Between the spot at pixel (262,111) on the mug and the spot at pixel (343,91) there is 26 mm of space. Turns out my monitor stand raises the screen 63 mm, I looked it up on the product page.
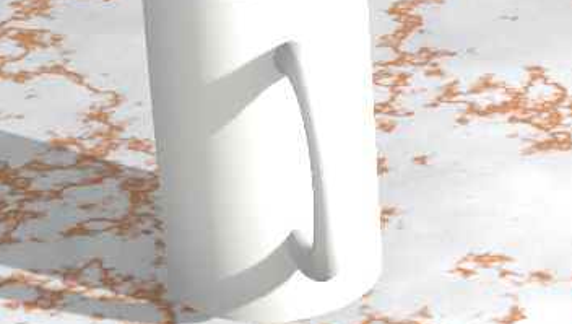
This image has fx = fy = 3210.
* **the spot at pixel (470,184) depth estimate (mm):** 1026
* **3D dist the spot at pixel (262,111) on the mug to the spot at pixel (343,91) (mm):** 26
